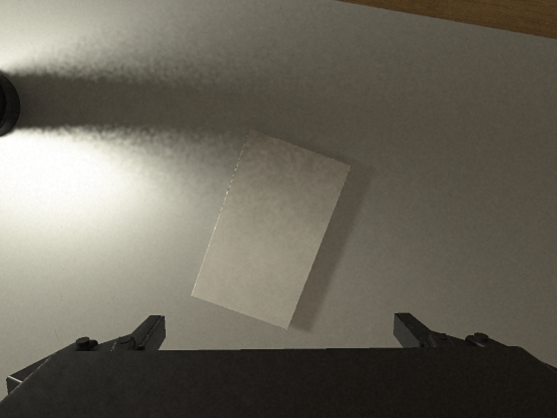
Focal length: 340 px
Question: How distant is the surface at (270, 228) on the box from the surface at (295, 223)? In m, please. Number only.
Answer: 0.03

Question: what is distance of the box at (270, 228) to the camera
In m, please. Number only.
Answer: 0.44

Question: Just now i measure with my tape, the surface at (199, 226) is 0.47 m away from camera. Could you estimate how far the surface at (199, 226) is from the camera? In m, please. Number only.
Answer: 0.47

